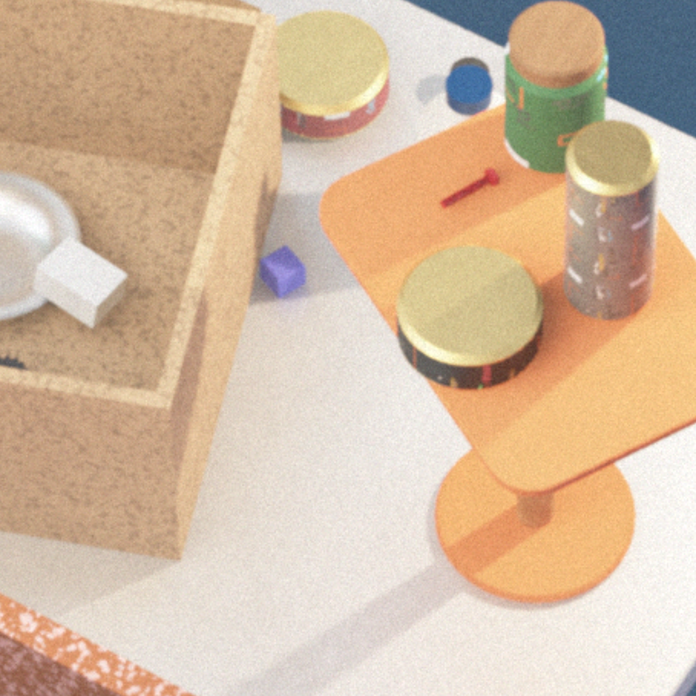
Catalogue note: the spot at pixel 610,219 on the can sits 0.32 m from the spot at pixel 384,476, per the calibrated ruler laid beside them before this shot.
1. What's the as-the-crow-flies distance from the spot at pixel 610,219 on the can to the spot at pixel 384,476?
0.32 m
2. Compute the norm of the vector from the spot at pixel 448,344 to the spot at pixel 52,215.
0.38 m
